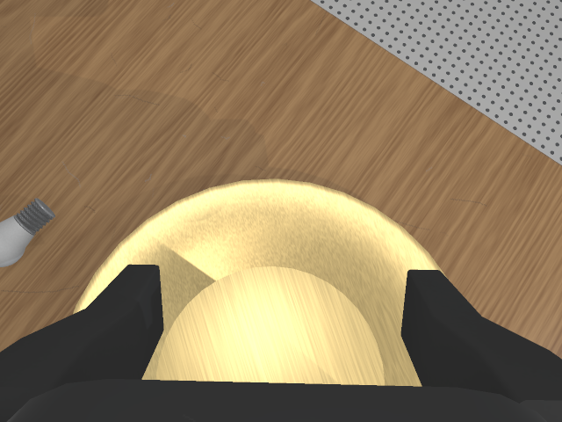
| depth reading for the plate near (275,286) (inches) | 10 |
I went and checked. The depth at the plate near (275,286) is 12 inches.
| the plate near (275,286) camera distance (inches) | 12 |
